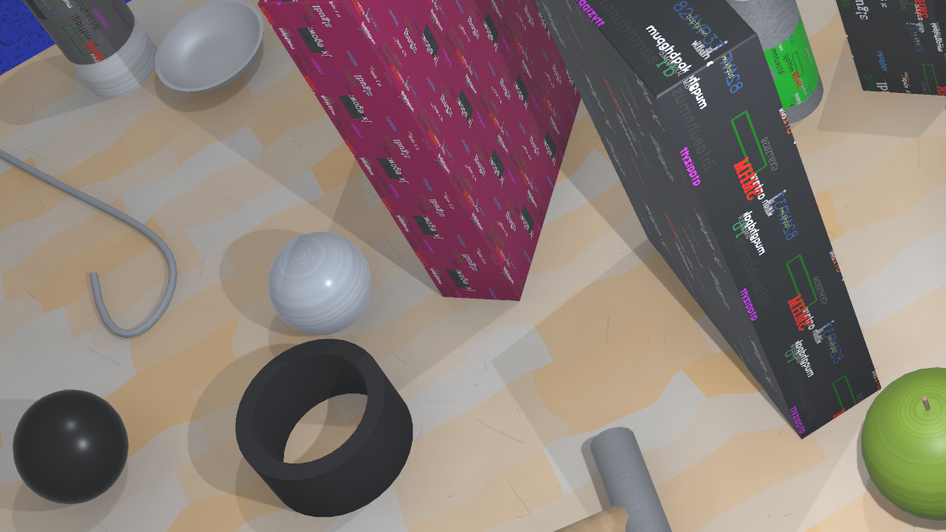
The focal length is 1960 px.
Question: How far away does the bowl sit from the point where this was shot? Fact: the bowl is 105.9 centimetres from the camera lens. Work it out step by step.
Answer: Distance ≈ 105.9 cm, as given
No estimate is needed, so the answer is 105.9 cm.
